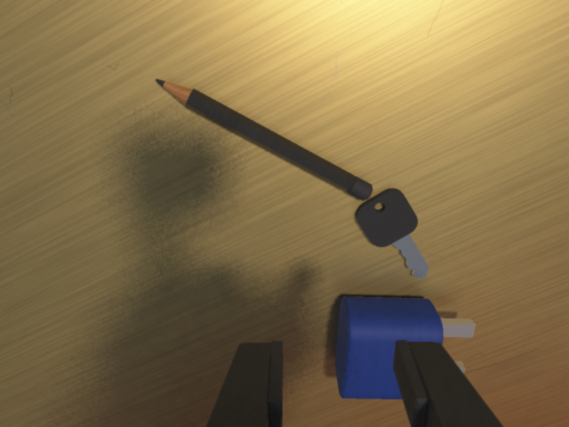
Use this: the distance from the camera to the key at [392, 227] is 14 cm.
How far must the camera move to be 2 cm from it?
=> 12 cm
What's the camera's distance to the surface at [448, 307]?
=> 15.5 cm
